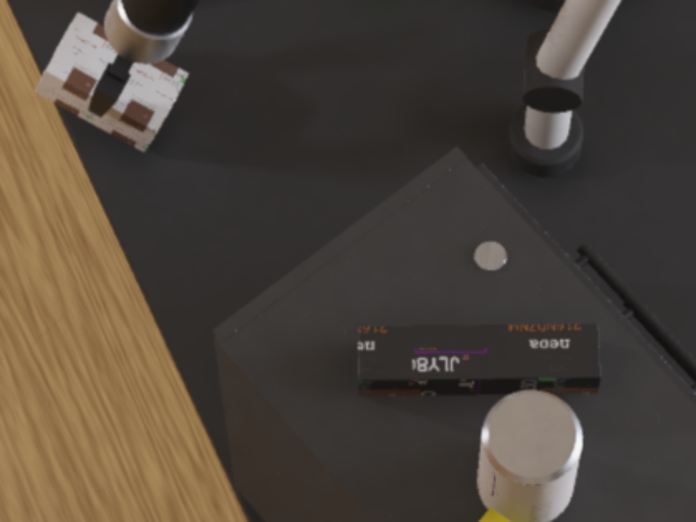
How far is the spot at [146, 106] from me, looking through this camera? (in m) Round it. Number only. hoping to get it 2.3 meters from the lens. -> 2.6
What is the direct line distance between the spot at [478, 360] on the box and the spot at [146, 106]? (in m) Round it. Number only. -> 0.6
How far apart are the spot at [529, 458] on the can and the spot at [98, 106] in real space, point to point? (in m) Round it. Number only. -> 0.7
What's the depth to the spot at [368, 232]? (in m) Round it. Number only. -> 2.3
